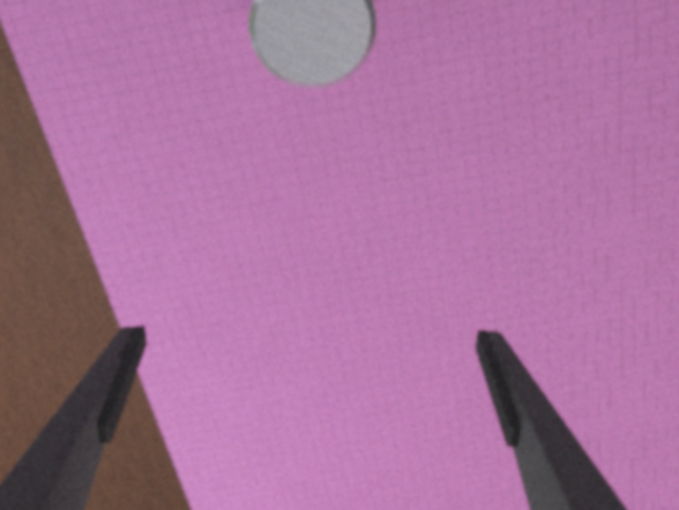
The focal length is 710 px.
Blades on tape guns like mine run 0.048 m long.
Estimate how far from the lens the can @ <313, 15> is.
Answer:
0.388 m
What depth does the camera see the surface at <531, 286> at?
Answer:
0.624 m
